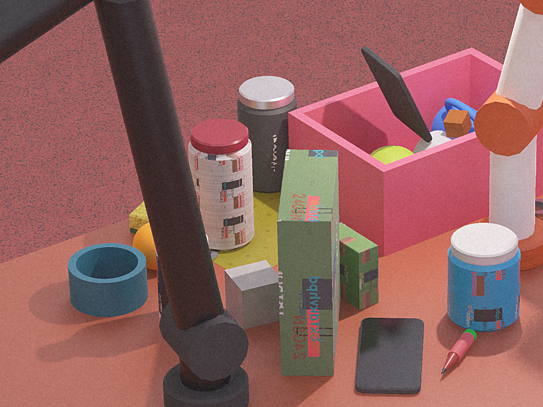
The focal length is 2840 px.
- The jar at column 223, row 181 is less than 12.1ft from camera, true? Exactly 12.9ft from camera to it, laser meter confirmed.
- No.
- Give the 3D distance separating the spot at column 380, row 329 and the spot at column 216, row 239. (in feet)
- 1ft.
